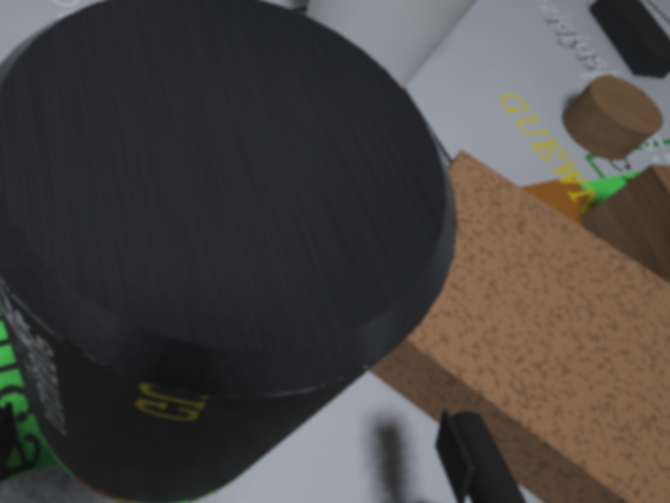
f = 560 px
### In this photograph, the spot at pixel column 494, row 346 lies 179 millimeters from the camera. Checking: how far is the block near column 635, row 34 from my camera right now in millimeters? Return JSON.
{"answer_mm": 345}

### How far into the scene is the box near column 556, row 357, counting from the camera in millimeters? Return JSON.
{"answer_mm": 185}

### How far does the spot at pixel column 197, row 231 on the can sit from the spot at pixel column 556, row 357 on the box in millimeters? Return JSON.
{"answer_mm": 146}

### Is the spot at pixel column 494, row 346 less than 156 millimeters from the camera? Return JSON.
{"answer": false}

